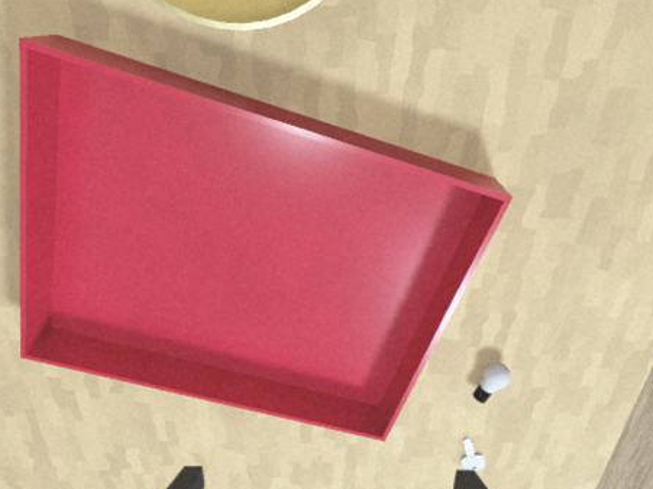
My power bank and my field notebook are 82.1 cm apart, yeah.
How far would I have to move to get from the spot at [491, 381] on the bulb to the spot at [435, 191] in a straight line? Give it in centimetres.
17.5 cm
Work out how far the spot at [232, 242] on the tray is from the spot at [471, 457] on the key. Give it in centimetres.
32.2 cm
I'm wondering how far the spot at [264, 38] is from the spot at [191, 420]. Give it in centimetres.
34.6 cm
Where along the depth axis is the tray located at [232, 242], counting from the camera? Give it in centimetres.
36.5 cm
